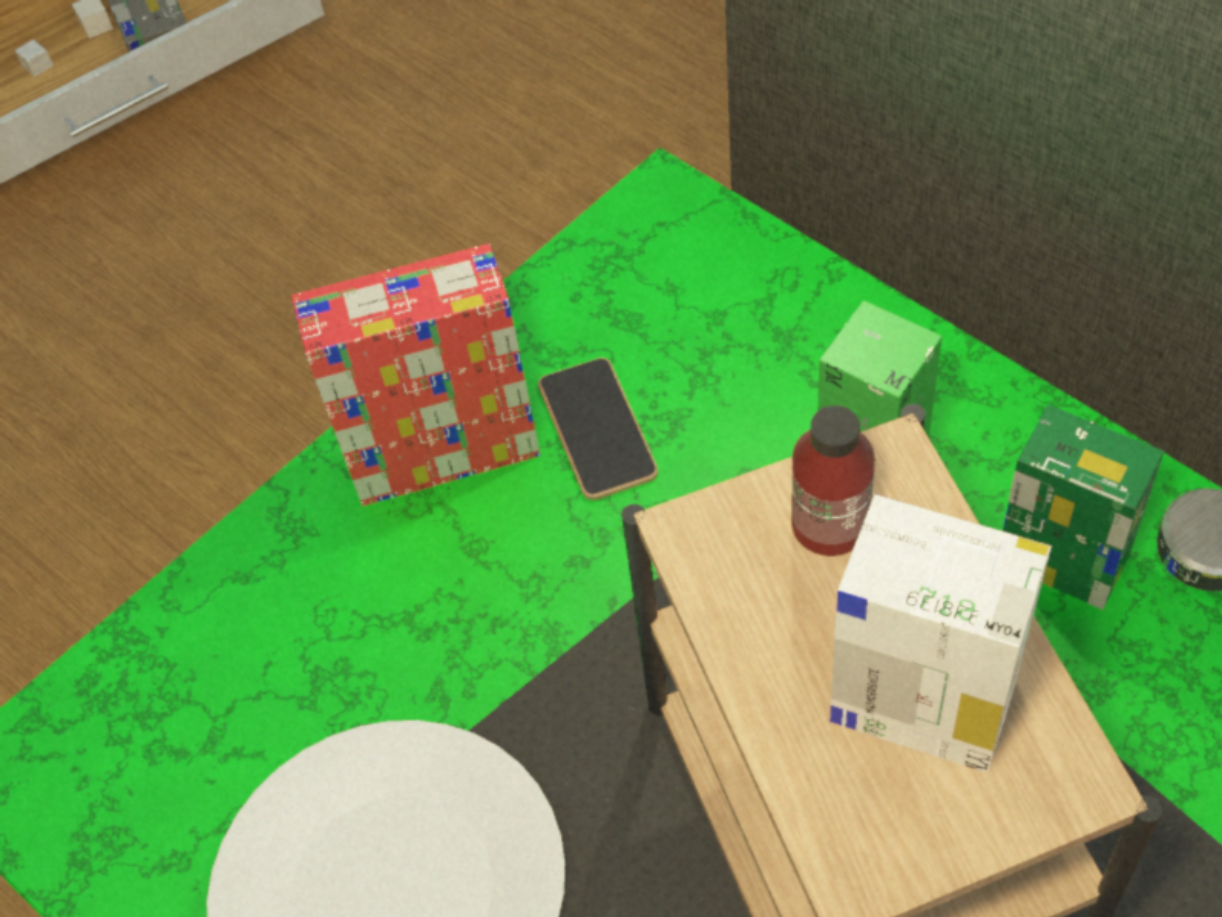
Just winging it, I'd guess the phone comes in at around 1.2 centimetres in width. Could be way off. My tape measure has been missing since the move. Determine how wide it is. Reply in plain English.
6.7 centimetres wide.
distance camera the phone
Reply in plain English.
150.3 centimetres.
